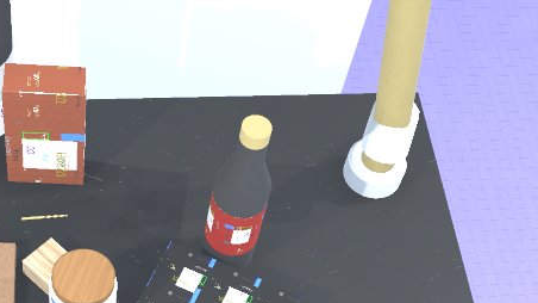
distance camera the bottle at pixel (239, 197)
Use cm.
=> 113.8 cm
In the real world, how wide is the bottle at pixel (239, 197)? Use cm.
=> 5.7 cm
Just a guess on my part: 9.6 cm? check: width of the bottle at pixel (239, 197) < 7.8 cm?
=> Yes
